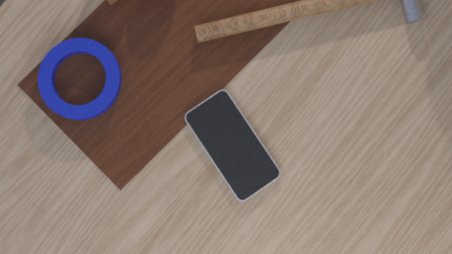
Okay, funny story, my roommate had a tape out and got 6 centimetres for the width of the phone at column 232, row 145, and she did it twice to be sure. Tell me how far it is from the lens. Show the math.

Real size = 6.0 cm, as given
Opposite edges: (211, 159), (254, 131)
Apparent size = √((254 - 211)² + (159 - 131)²) = 51 px
Focal length ≈ 1460 px
Depth = focal length · real size / apparent size = 1460 · 6.0 / 51 = 171.8 cm
